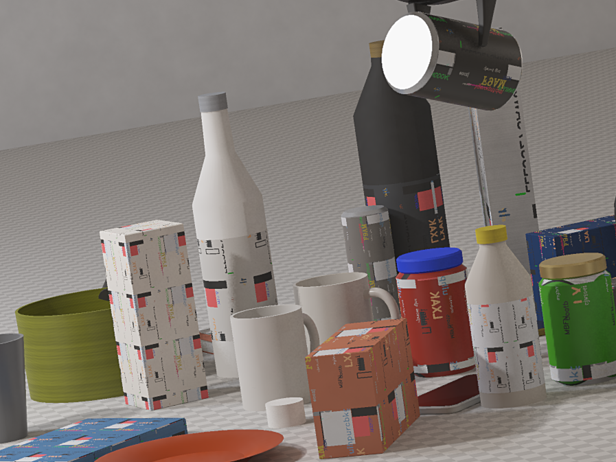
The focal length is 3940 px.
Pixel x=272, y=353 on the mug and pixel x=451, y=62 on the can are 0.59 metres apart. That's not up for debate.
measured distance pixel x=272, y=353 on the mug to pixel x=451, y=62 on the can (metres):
0.59
